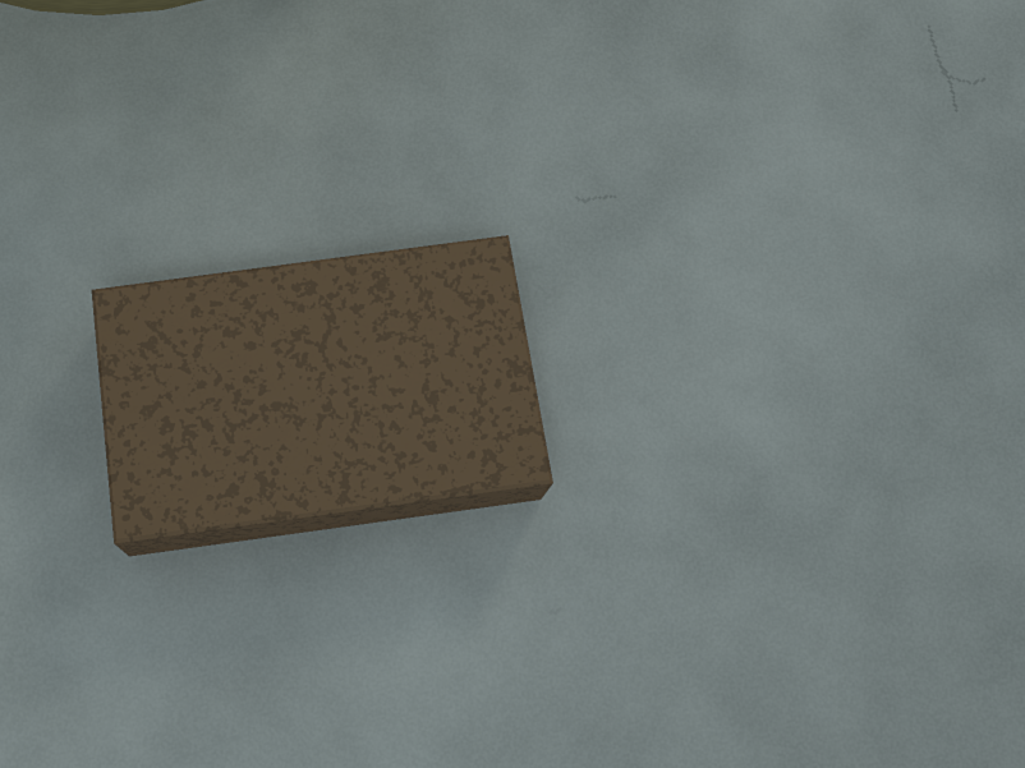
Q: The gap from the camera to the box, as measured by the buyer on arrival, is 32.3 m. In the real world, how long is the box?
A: Around 9.7 centimeters long.
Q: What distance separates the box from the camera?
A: 32.3 m can't be right. It looks like about 32.3 centimeters.
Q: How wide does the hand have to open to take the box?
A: 6.1 centimeters
